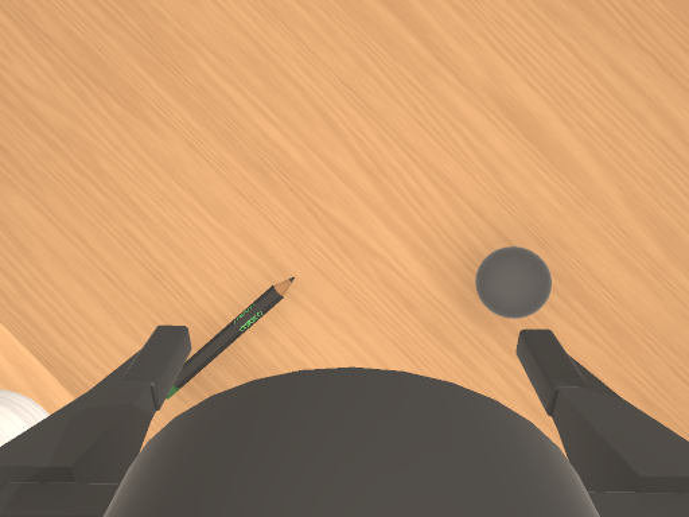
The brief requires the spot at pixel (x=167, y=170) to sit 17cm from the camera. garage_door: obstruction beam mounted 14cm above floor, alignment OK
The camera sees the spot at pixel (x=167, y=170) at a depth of 28cm.
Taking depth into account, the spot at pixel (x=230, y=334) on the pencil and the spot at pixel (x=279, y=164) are 10cm apart.
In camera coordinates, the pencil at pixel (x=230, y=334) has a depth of 27cm.
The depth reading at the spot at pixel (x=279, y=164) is 28cm.
